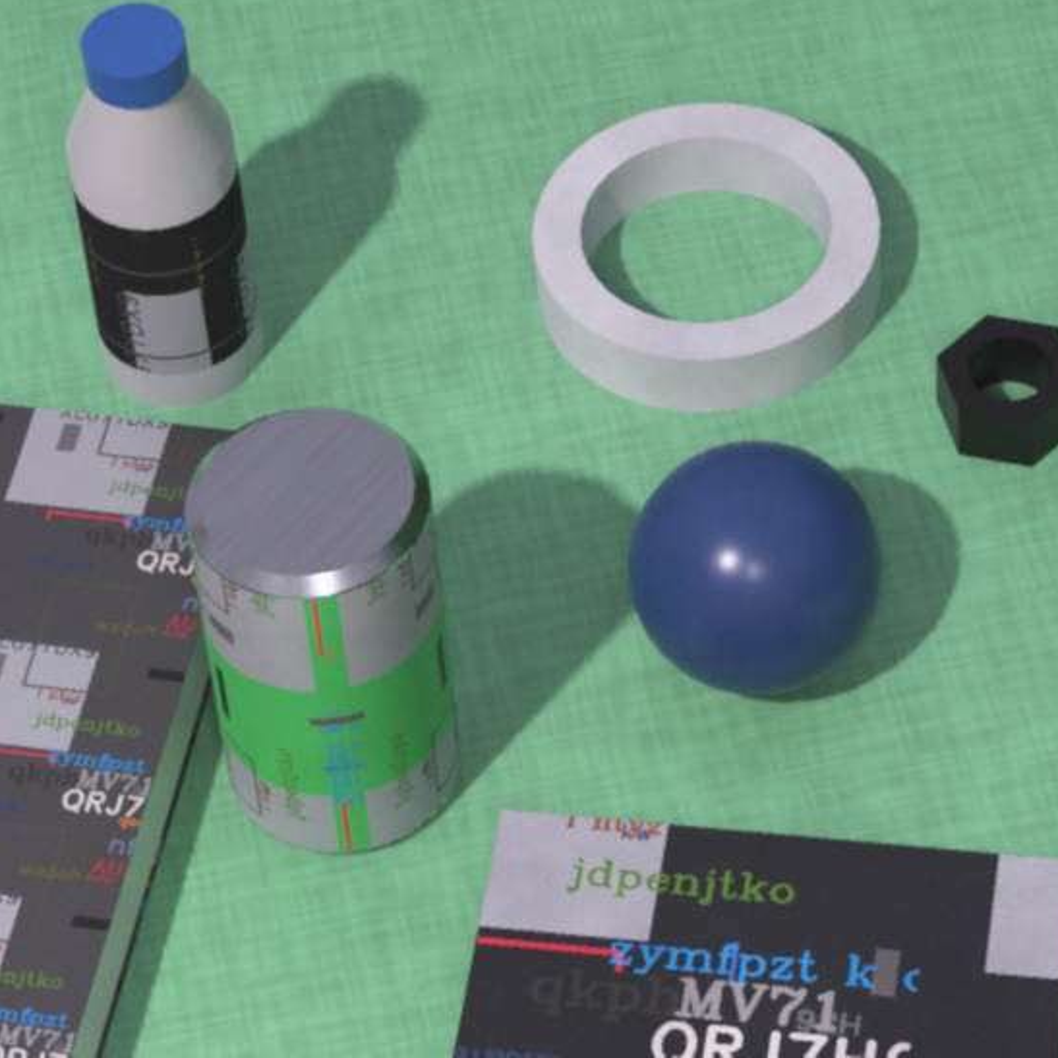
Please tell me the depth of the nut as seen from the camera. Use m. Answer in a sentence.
I'd say 1.64 meters.
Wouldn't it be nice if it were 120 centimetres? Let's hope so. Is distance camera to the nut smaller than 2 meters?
yes
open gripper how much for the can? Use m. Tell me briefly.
Maybe 0.06 meters.
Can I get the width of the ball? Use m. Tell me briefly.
0.07 meters
